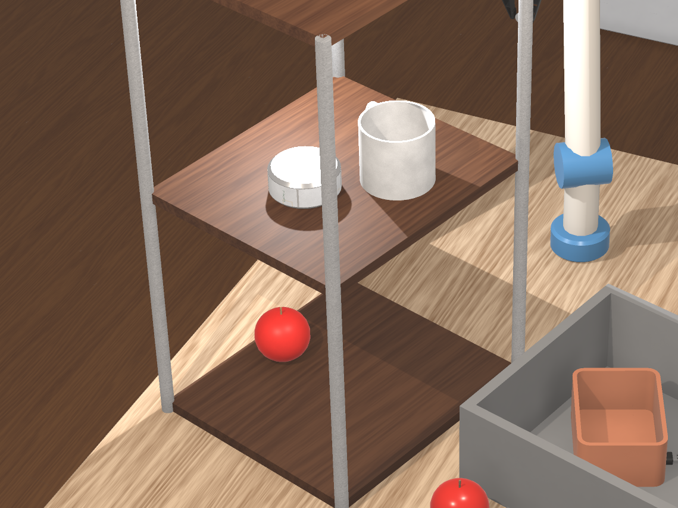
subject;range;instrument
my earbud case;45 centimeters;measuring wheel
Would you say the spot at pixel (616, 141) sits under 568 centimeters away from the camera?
yes
